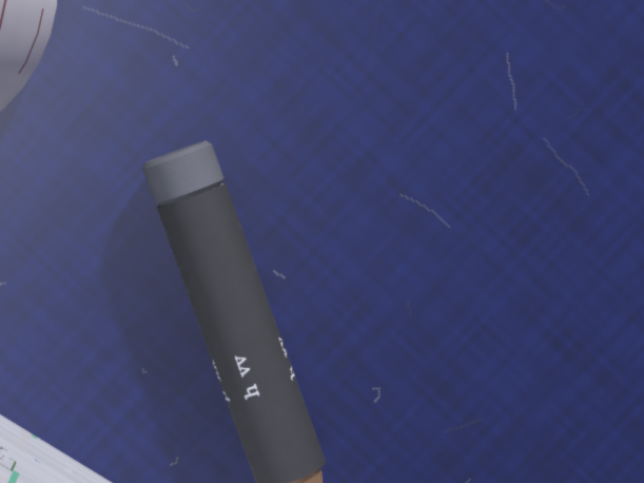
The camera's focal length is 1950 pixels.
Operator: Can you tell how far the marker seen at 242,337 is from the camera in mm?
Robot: About 432 mm.
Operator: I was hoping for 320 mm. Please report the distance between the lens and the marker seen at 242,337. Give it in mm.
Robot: About 432 mm.
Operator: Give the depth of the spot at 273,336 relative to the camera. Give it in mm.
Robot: About 436 mm.
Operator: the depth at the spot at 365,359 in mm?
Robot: About 451 mm.
